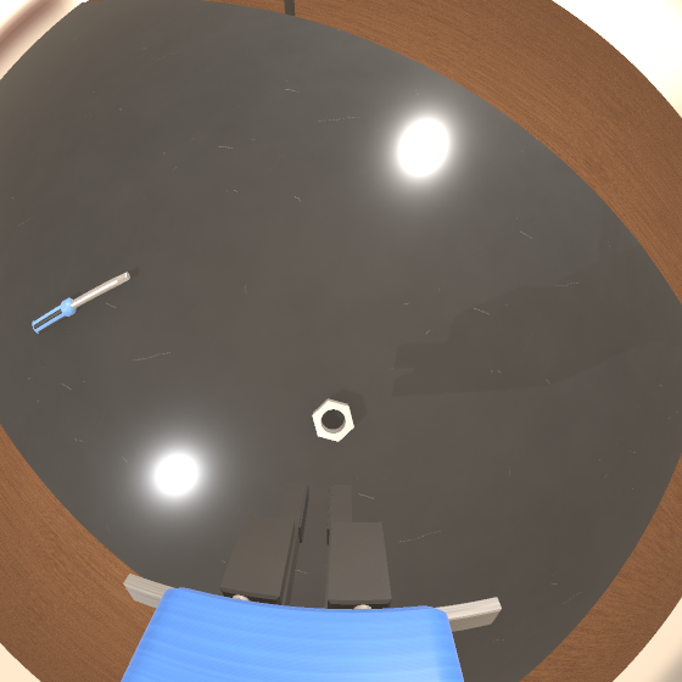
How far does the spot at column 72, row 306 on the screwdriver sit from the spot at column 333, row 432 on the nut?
Straight line: 246 mm.
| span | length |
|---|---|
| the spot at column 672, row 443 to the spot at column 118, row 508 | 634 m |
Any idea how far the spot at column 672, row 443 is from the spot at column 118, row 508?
Roughly 634 mm. The 634 m figure must have the wrong number or unit.
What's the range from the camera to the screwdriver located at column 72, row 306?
About 211 mm from the camera.
